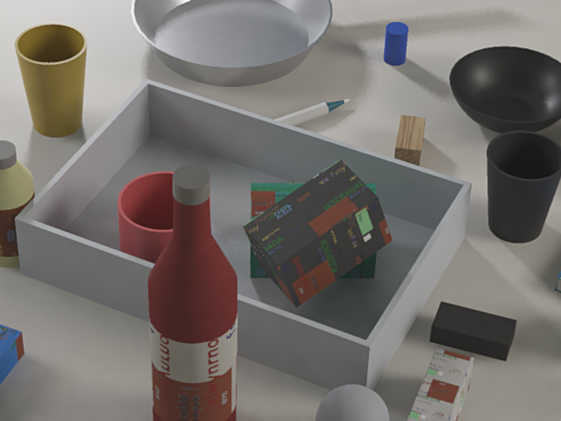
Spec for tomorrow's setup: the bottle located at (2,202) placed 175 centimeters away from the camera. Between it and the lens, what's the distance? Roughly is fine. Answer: That's 158 centimeters.
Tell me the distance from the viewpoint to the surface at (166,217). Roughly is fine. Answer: It's roughly 166 centimeters from the lens.
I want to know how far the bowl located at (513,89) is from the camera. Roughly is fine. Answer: 188 centimeters.
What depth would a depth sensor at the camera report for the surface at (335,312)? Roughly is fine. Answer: That's 160 centimeters.
